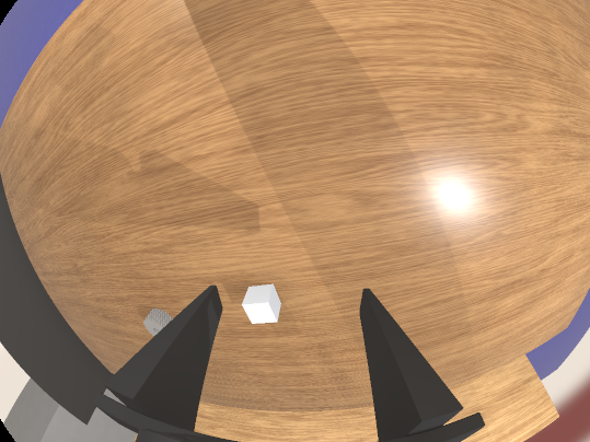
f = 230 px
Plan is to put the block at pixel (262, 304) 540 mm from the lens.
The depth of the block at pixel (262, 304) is 174 mm.
